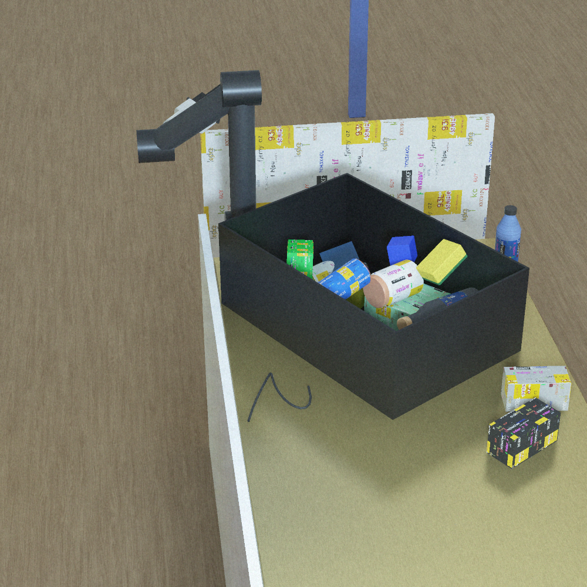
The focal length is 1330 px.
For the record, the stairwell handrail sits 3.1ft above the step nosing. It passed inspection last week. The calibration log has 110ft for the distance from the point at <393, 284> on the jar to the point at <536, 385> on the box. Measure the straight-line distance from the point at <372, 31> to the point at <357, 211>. About 10.8ft apart.
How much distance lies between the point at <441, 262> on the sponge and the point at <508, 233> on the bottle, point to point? Roughly 1.1ft in a straight line.
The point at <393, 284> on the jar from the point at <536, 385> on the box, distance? About 1.3ft, going by the photo. Is 110ft a typo?
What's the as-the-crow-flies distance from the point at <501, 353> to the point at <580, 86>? approx 10.4ft
